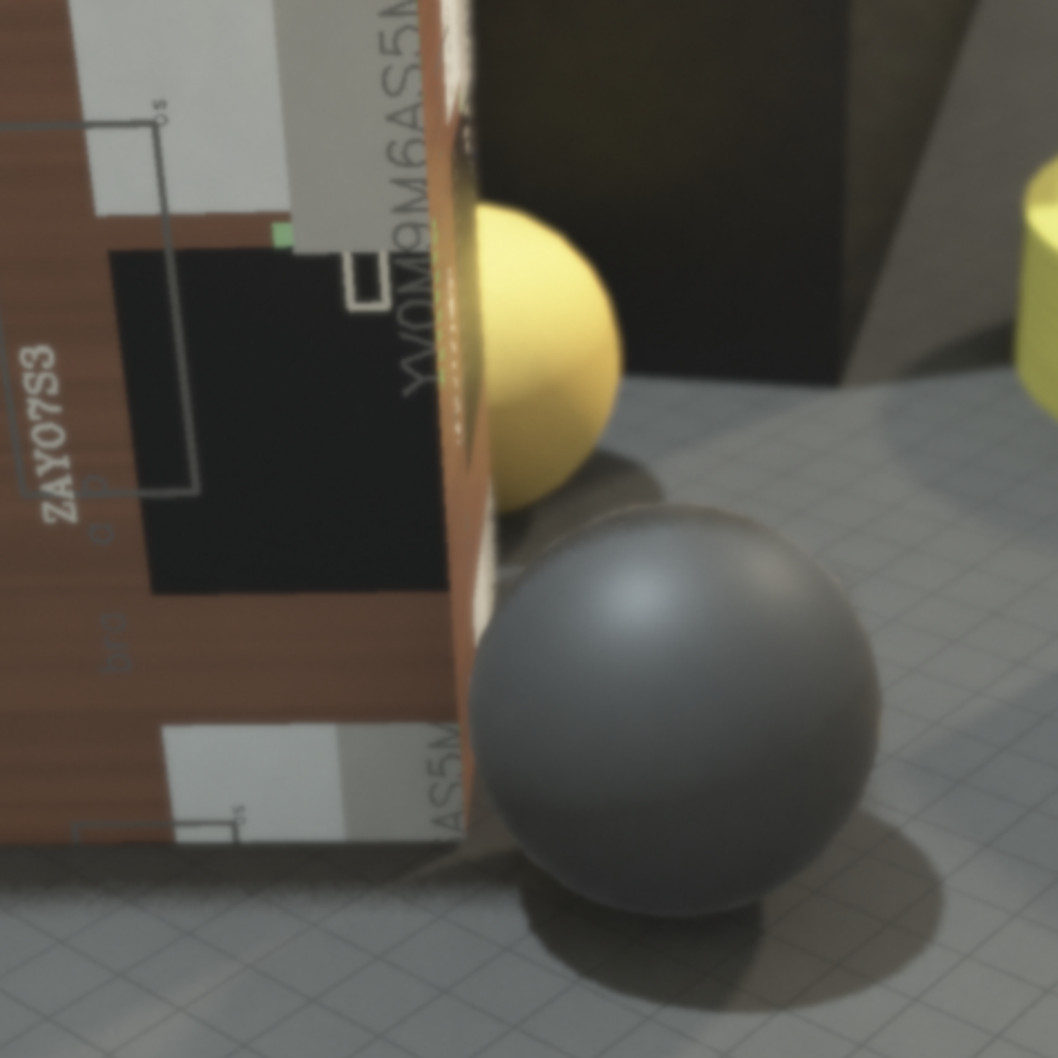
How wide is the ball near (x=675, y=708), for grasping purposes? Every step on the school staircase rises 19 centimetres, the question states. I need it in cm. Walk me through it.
Depth ≈ 22.5 cm
Edge pixels: (467, 709), (880, 709)
Size in the image = 880 − 467 = 413 px
Focal length ≈ 2420 px
Actual size = depth × size in the image ÷ focal length = 22.5 × 413 ÷ 2420 = 3.8 cm
